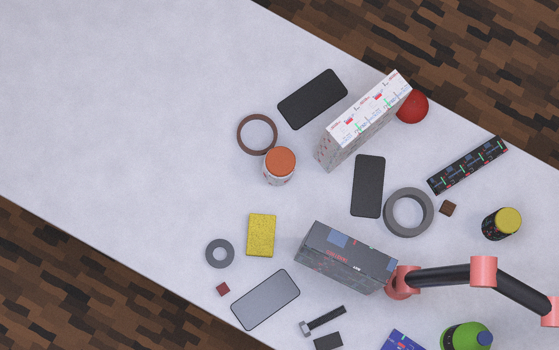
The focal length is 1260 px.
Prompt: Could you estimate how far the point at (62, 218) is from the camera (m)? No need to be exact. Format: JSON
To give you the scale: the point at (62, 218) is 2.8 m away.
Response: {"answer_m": 2.8}

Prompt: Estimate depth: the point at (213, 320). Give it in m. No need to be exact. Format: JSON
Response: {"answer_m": 3.4}

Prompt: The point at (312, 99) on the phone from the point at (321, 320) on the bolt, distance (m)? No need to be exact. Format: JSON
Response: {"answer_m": 0.5}

